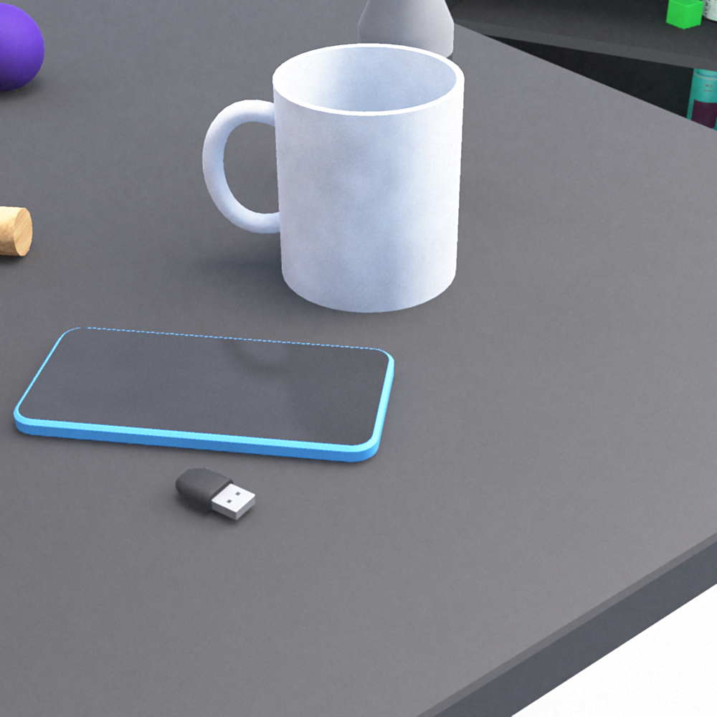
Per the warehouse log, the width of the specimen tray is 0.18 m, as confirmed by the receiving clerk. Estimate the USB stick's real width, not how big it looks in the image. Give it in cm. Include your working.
Depth: about 47.3 cm
Endpoints: (206, 511), (223, 474)
Apparent size = sqrt((223 - 206)^2 + (511 - 474)^2) = 41 px
Focal length: about 1230 px
Real size = depth * apparent size / focal length = 47.3 * 41 / 1230 = 1.6 cm
